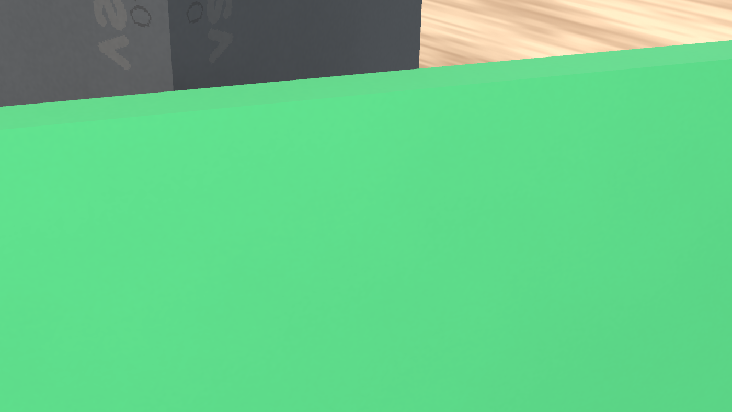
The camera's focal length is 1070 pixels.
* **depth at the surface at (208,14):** 5.5 inches.
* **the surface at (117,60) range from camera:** 5.5 inches.
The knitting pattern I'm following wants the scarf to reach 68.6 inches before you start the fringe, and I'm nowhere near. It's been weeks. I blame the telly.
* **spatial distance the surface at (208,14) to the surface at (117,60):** 0.5 inches.
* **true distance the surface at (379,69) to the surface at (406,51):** 0.4 inches.
